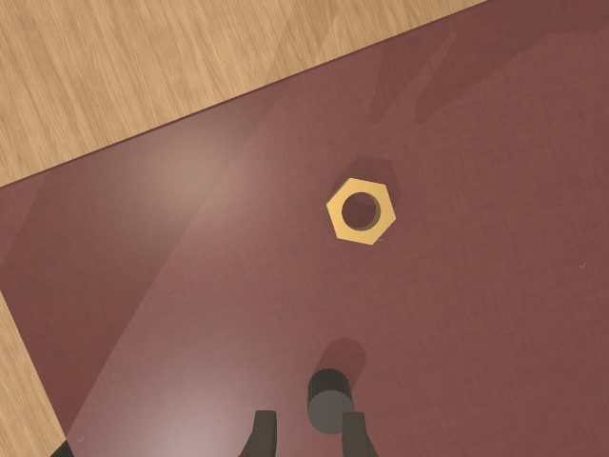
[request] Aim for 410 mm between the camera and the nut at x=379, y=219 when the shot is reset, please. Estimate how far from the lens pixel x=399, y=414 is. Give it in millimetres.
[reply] About 253 mm
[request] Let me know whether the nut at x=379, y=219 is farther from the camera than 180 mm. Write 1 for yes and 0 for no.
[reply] 1
